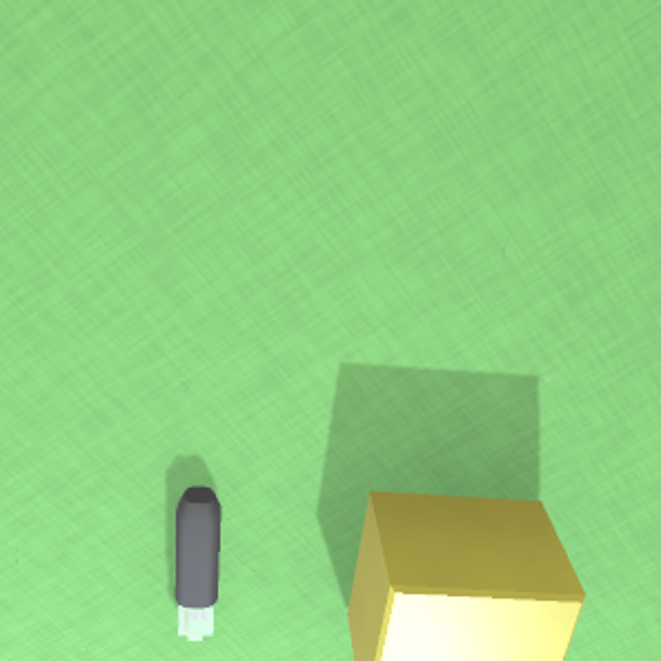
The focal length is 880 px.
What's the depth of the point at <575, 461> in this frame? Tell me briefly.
The camera is 290 mm from the point at <575, 461>.

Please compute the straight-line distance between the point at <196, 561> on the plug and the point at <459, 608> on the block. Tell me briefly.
Roughly 81 mm.

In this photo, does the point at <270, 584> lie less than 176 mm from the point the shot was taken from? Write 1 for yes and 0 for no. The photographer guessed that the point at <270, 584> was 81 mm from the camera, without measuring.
0

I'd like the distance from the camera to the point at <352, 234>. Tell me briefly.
Roughly 244 mm from the viewpoint.

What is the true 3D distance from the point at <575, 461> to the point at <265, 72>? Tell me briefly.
Roughly 158 mm in a straight line.

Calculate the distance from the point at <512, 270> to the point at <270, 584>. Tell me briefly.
The distance is about 135 mm.

